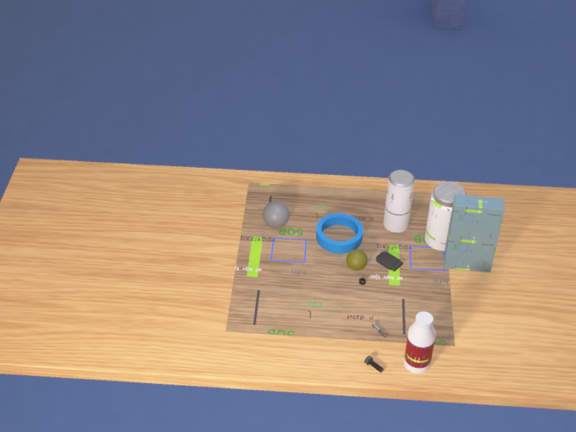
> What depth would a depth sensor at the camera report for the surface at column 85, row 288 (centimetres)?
Around 185cm
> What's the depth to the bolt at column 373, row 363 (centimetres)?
Around 171cm
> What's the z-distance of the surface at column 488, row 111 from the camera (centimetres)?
Around 380cm
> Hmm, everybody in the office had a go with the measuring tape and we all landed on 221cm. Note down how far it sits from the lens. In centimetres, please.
221cm
